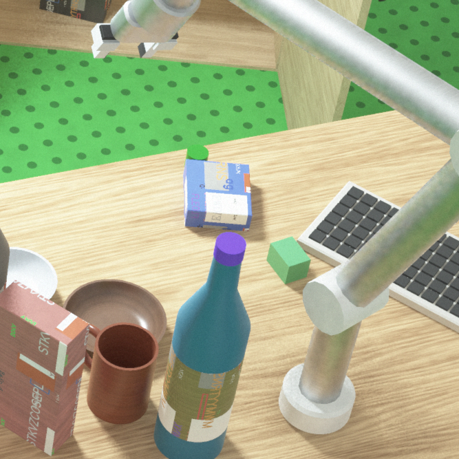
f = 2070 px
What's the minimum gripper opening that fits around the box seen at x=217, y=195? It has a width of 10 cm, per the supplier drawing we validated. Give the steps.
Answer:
Physical size ~ 10.0 cm (given)
So the width is 10.0 cm.
